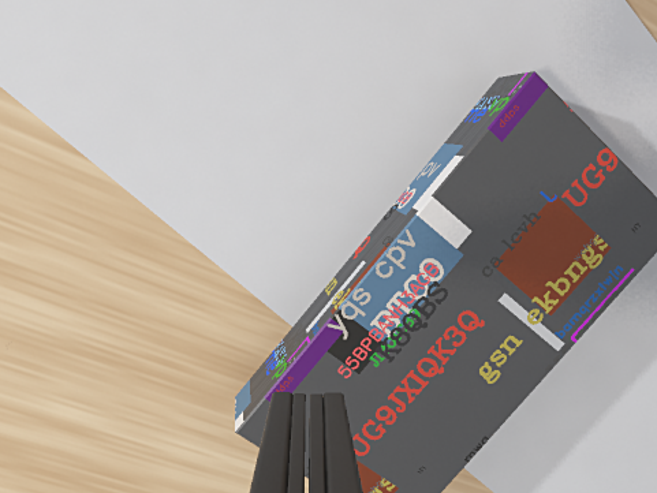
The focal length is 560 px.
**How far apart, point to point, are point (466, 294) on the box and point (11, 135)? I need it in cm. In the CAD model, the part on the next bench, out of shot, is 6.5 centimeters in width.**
19 centimeters

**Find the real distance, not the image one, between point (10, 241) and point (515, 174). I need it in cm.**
21 centimeters

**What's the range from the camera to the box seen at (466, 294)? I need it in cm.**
23 centimeters

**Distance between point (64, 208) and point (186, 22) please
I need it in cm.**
9 centimeters

